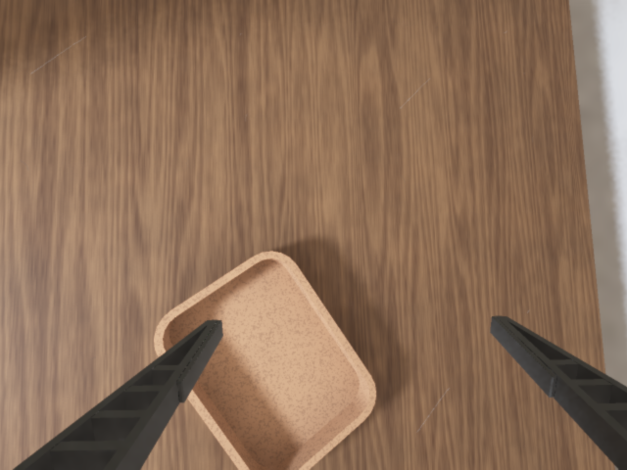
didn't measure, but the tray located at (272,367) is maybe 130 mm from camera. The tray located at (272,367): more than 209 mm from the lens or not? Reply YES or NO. YES
